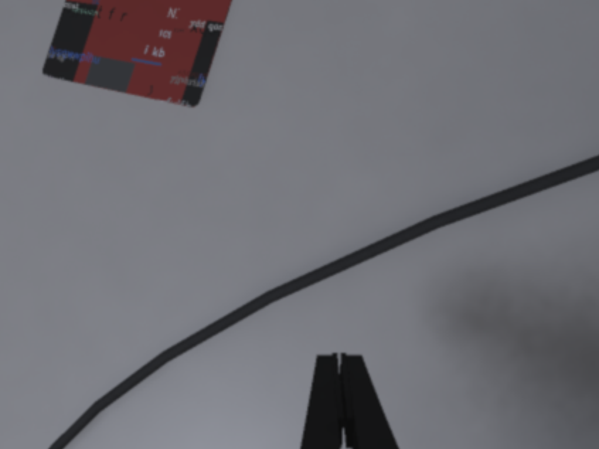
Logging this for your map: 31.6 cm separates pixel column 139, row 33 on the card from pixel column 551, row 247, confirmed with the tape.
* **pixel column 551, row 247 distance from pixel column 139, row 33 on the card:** 31.6 cm
